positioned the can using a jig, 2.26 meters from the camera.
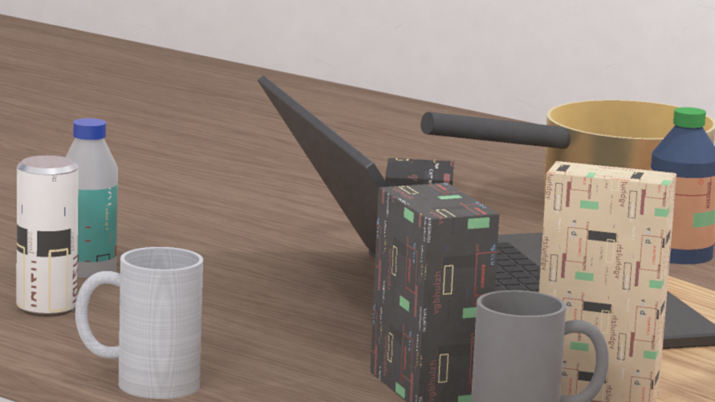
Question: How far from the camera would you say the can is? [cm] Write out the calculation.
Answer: Distance from the camera = 226.0 cm, as given
So the depth is 226.0 cm.
